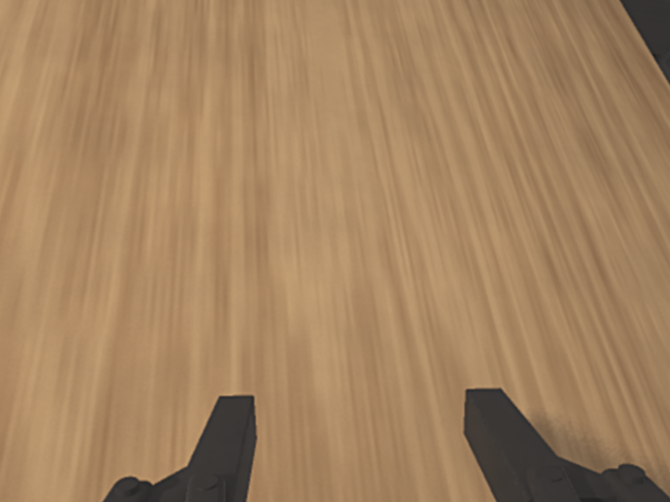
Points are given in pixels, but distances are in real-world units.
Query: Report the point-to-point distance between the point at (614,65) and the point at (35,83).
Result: 40 centimetres
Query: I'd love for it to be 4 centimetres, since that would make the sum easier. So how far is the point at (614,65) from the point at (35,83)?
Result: 40 centimetres
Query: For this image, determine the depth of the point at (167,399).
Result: 22 centimetres
